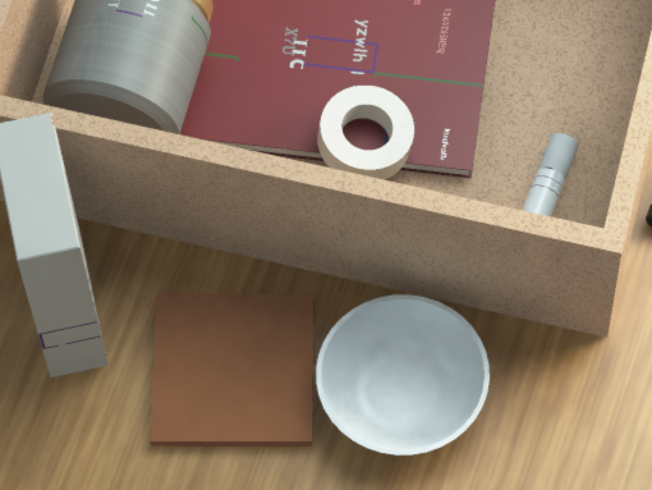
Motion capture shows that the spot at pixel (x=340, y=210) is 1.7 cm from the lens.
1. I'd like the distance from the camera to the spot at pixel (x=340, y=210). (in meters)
I think there's been a mix-up: it looks like 1.67 meters, not 1.7 cm.
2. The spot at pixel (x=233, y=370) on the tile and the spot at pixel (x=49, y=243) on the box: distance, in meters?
roughly 0.19 meters
